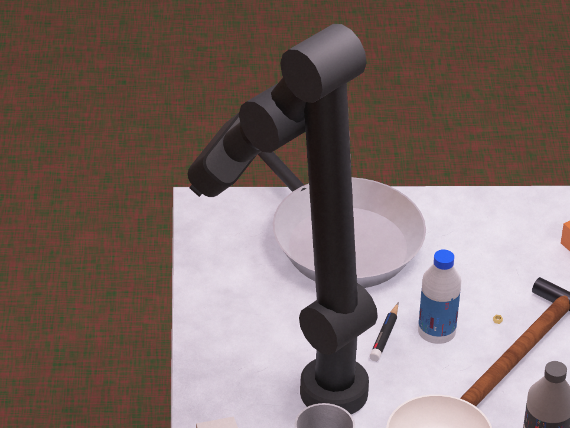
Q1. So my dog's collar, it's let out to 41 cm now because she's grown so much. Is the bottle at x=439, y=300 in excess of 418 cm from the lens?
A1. No.

